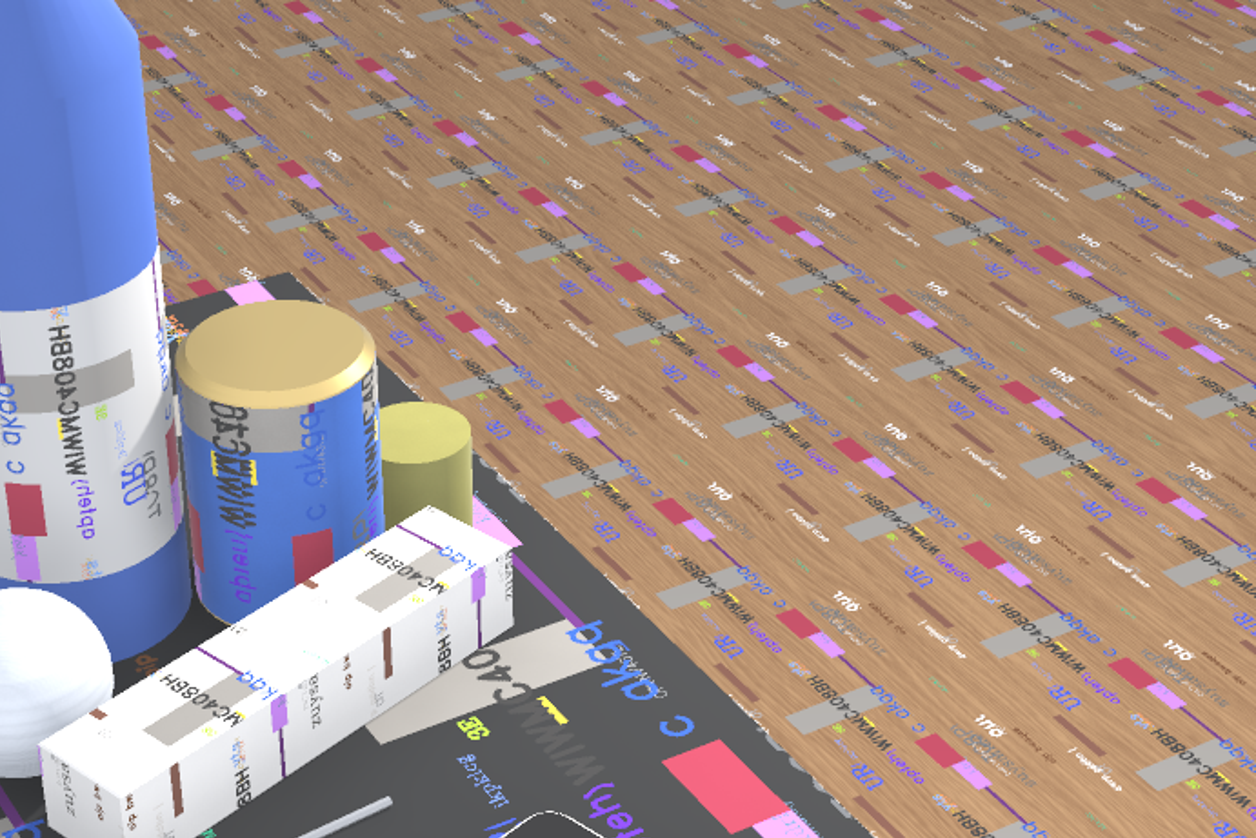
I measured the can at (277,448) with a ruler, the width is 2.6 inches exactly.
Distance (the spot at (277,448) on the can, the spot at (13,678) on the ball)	4.7 inches
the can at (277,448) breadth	2.6 inches
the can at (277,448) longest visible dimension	3.9 inches
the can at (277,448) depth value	36 inches
